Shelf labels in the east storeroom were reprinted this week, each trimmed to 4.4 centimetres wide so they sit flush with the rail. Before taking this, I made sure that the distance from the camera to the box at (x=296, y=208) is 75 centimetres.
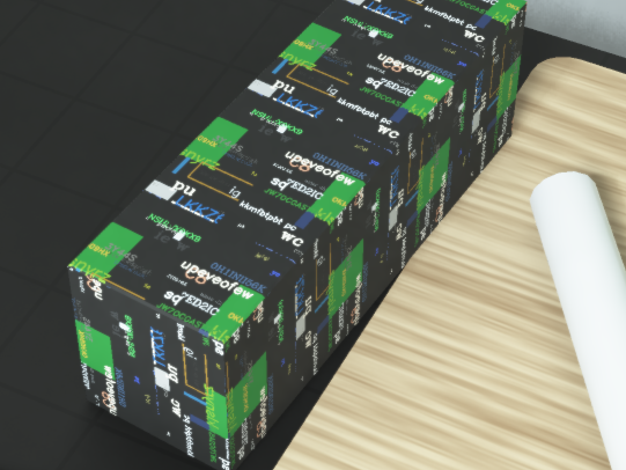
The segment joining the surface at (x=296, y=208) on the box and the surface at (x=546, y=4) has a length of 78 centimetres.
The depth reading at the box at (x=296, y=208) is 75 centimetres.
